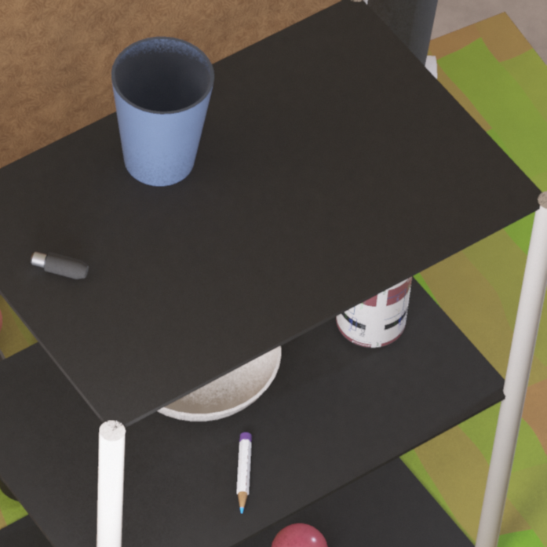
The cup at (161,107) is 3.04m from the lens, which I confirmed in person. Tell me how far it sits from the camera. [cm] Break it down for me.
Depth = 304.0 cm (given)
So the depth is 304.0 cm.
